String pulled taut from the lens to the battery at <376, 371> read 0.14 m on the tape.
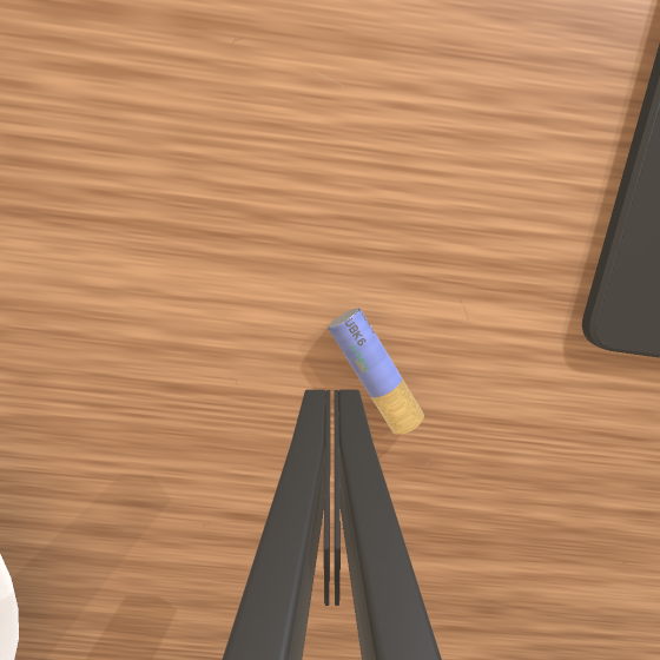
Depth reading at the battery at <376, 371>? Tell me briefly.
0.14 m, going by the figure you gave.

